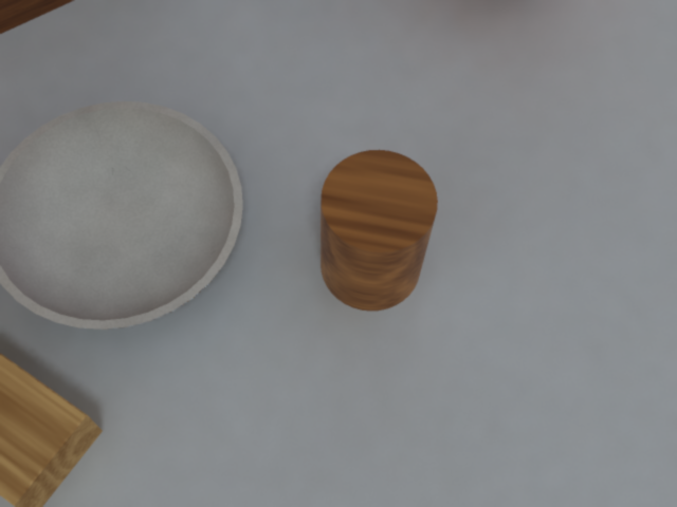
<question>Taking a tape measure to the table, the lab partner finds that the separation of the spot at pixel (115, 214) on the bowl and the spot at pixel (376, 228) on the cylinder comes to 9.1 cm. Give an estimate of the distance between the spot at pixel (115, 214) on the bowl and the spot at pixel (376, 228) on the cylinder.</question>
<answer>9.1 cm</answer>
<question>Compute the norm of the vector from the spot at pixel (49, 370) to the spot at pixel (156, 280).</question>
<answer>4 cm</answer>
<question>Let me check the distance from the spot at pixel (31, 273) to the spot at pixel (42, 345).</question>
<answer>2.2 cm</answer>
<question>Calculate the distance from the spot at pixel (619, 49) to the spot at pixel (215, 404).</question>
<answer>18.8 cm</answer>
